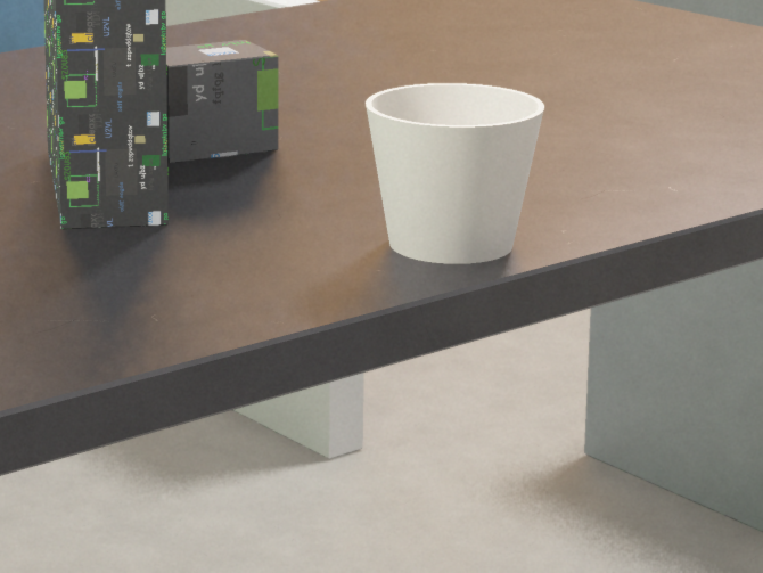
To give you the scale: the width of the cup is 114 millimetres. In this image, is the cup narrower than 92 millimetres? no
